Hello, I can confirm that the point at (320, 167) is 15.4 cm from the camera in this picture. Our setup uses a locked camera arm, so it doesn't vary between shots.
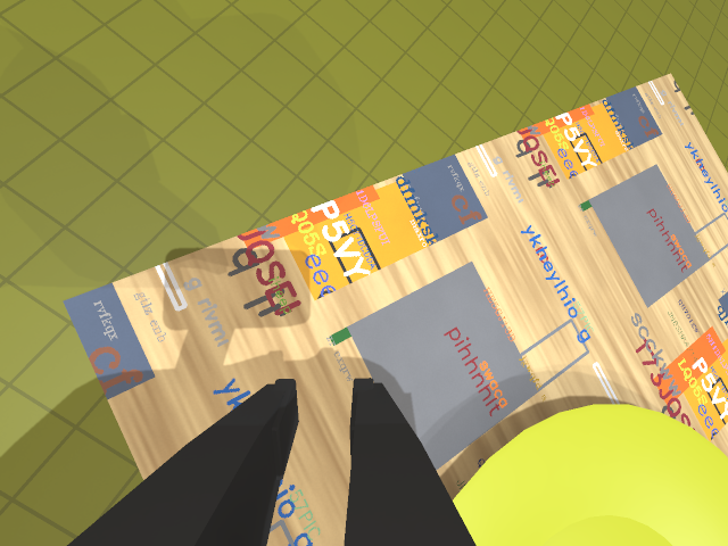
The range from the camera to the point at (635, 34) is 24.3 cm.
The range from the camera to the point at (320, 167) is 15.4 cm.
